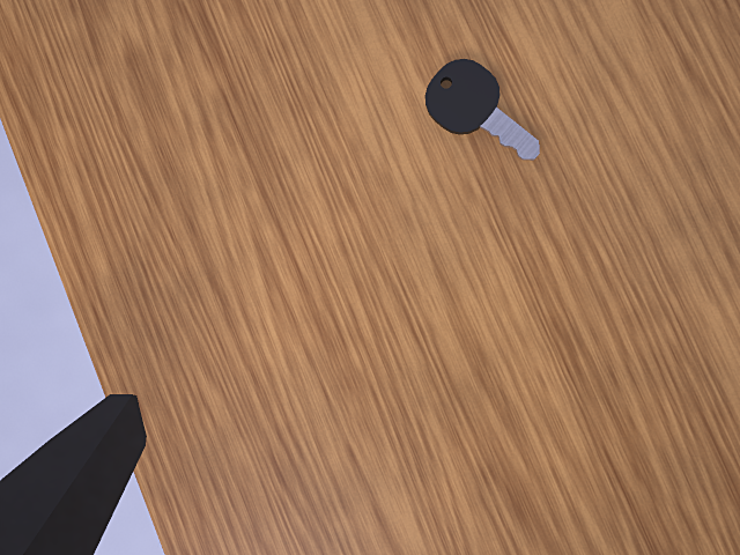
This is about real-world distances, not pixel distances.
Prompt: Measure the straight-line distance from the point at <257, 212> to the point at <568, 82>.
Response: Roughly 11.8 cm.

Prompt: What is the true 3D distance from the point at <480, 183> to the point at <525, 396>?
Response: Roughly 7.5 cm.

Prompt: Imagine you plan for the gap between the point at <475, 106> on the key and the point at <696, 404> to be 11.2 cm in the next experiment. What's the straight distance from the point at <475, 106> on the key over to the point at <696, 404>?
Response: Roughly 12.2 cm.

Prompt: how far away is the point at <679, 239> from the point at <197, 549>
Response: Roughly 20.3 cm.

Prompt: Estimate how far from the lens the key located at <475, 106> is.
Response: Roughly 18 cm.

